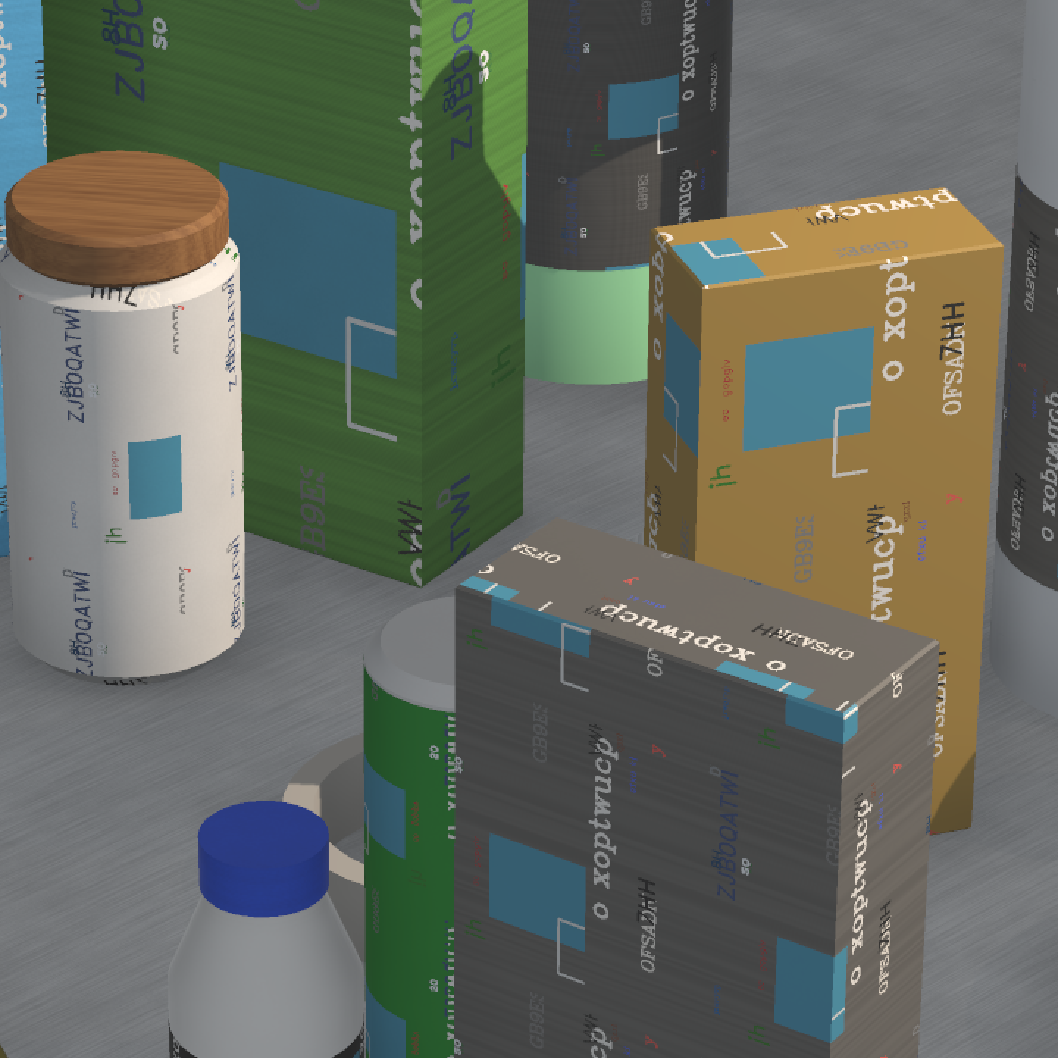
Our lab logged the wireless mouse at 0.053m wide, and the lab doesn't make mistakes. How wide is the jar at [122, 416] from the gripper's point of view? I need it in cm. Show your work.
Distance from the camera: about 150.7 cm
Opposite edges: (4, 421), (241, 415)
Span in pixels = sqrt((241 - 4)^2 + (421 - 415)^2) = 237 px
Focal length: about 5340 px
Actual span = distance from the camera * span in pixels / focal length = 150.7 * 237 / 5340 = 6.7 cm
